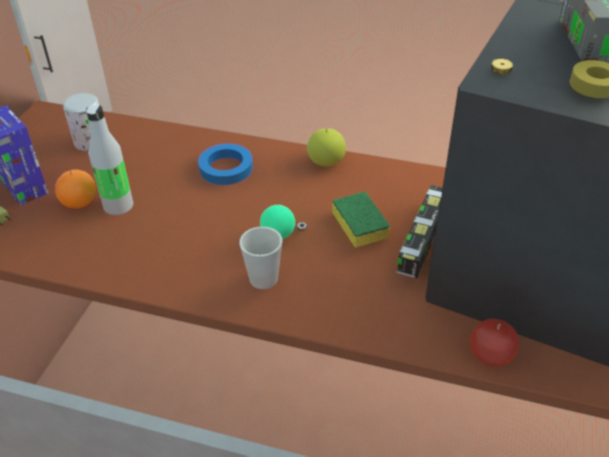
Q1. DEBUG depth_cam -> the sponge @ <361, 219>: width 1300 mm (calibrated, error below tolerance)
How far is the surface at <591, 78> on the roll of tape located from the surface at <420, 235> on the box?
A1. My estimate is 455 mm.

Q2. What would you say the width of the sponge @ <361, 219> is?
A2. Roughly 80 mm. The 1300 mm figure must have the wrong number or unit.

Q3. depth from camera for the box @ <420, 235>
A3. Somewhere near 1295 mm.

